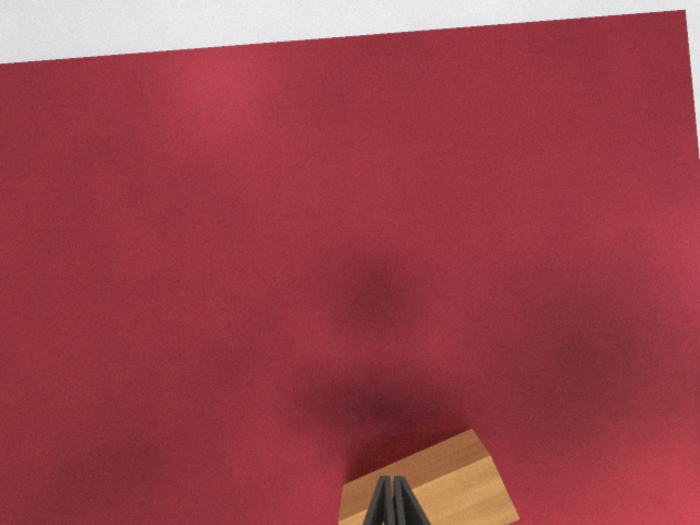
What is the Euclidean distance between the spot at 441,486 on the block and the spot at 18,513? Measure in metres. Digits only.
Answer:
0.177
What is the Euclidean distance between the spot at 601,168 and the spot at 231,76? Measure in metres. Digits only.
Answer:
0.16
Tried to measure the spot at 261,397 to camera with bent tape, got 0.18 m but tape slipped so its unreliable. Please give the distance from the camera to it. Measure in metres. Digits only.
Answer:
0.177
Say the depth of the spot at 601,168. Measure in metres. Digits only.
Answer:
0.175
